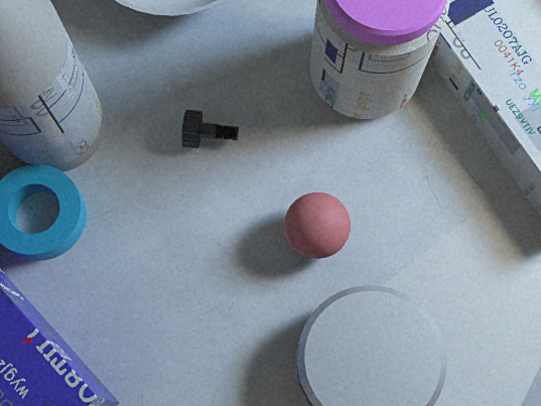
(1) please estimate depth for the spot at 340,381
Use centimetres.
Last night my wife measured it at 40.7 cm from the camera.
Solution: The distance from the camera to the spot at 340,381 is 40.7 cm.
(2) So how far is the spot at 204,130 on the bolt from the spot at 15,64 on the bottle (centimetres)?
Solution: The vector from the spot at 204,130 on the bolt to the spot at 15,64 on the bottle has a length of 12.7 cm.
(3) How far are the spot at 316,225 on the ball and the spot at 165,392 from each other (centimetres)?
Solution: Straight-line distance, the spot at 316,225 on the ball to the spot at 165,392: 11.4 cm.
